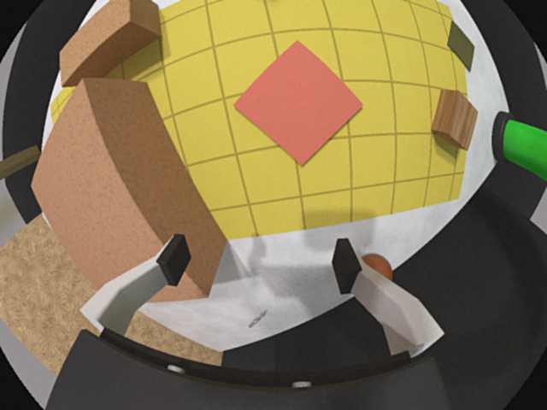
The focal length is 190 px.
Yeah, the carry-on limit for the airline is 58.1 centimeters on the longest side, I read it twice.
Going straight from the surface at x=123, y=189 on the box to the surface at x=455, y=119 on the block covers 29.9 centimeters.
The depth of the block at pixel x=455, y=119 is 12 centimeters.
